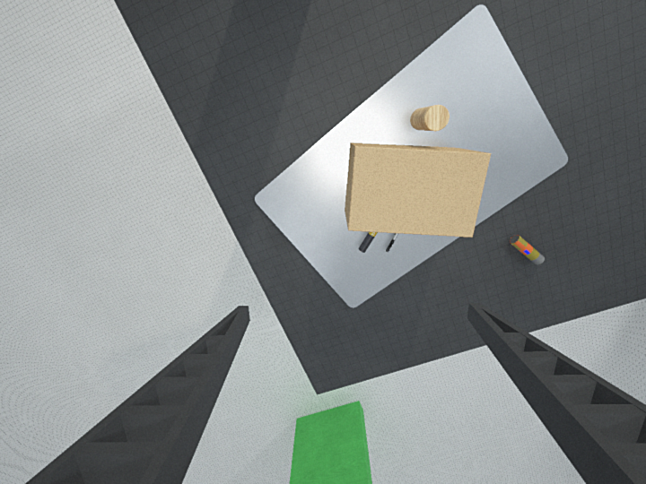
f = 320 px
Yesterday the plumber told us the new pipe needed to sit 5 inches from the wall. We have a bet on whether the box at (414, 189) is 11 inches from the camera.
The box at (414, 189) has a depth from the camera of 13 inches.
